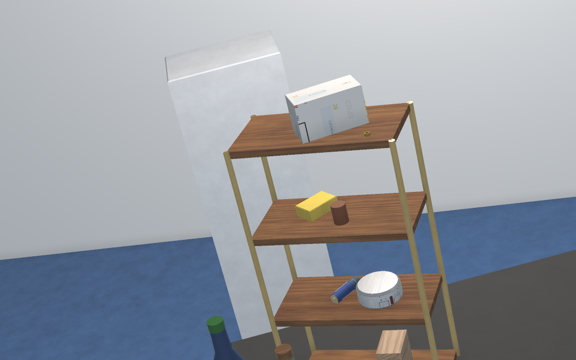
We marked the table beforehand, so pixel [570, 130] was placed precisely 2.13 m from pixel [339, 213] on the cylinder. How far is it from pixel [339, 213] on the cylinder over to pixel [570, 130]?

2.13 m

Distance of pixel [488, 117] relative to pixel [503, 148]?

approximately 0.13 m

